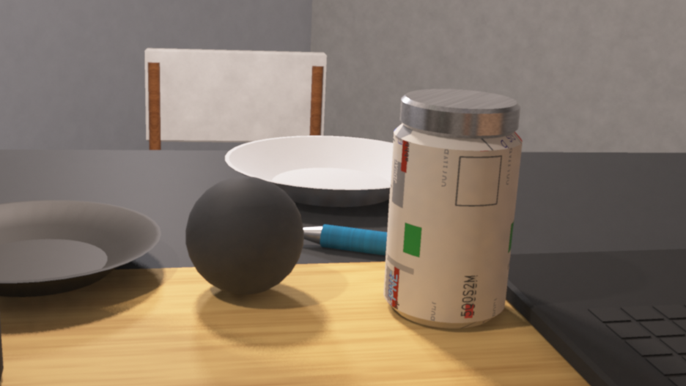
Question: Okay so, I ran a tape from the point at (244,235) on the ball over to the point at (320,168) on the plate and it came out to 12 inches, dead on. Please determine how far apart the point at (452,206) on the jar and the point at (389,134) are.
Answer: 146.8 inches

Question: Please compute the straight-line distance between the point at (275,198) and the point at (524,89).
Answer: 132.2 inches

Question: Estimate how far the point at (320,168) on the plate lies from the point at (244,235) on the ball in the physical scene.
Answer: 12 inches

